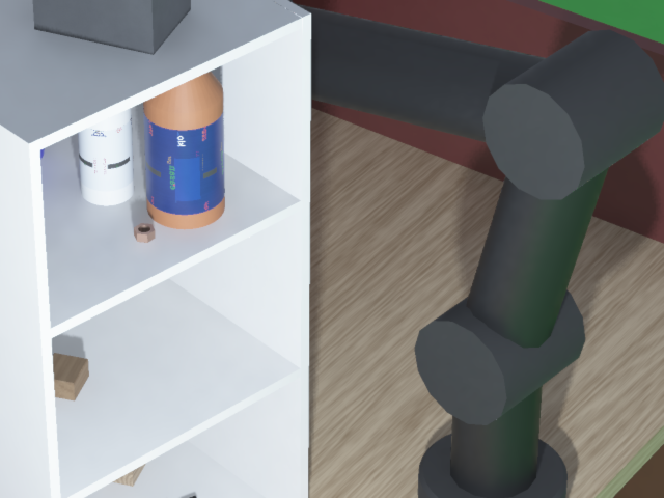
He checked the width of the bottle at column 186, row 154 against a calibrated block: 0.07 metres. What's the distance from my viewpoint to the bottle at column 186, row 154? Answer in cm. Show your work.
Actual size = 7.0 cm (given)
Opposite edges: (145, 151), (223, 149)
Size in pixels = √((223 − 145)² + (151 − 149)²) = 78 px
Focal length ≈ 2840 px
Distance = focal length × actual size / size in pixels = 2840 × 7.0 / 78 = 254.9 cm
